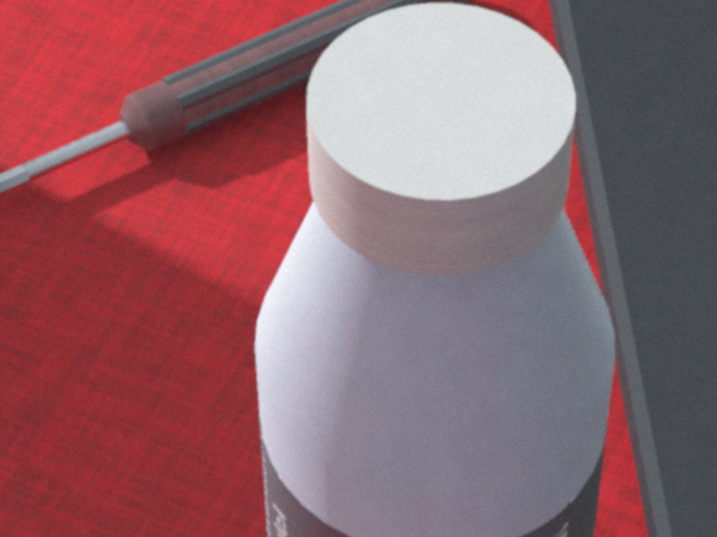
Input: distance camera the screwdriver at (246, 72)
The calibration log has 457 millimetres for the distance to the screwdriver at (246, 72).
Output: 457 millimetres
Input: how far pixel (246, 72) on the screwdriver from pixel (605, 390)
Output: approx. 175 millimetres
